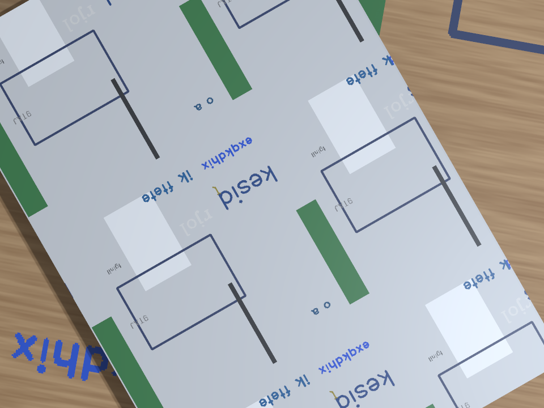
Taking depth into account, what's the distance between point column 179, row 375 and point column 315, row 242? 7.2cm
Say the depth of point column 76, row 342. 32.2cm
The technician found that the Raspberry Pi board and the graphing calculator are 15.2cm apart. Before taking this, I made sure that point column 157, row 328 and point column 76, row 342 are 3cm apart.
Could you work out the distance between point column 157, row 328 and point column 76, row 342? 3cm
